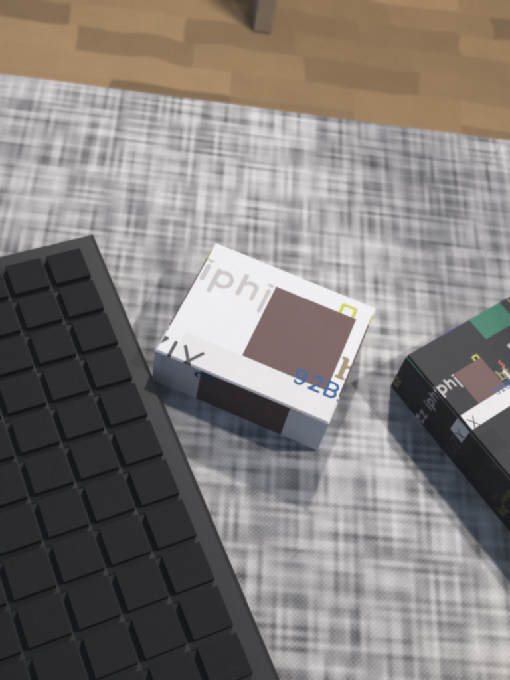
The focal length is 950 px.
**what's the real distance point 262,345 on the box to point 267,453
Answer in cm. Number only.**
5

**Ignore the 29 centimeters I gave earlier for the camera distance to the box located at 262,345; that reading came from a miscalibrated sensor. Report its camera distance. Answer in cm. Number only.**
42

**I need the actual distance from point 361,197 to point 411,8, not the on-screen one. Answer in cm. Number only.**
136

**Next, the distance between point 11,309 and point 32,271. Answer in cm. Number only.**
2

